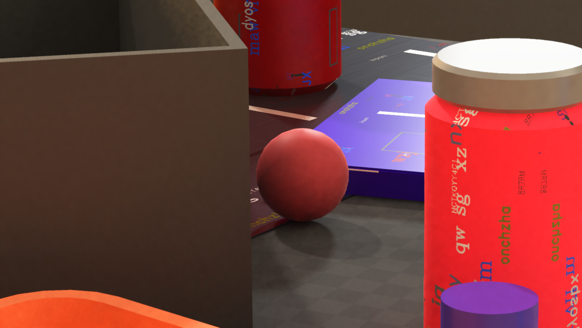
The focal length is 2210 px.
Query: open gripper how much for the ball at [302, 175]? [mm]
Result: The ball at [302, 175] measures 42mm across.
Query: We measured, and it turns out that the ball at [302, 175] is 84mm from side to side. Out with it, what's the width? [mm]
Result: In reality, the ball at [302, 175] is 84mm wide.
